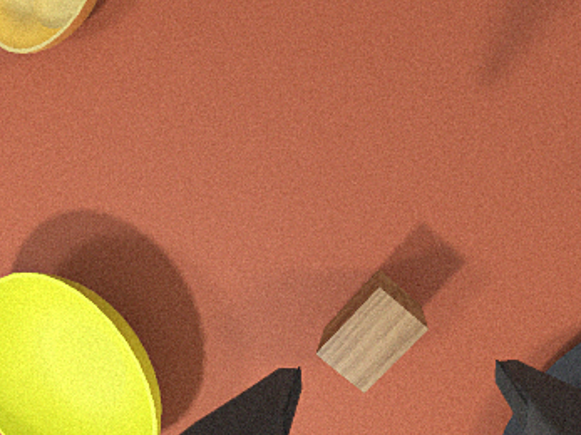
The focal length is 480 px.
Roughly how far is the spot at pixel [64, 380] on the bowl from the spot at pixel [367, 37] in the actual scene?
About 36.7 centimetres.
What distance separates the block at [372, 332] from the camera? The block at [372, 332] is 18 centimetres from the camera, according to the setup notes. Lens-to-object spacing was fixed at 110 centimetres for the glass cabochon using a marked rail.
18 centimetres.
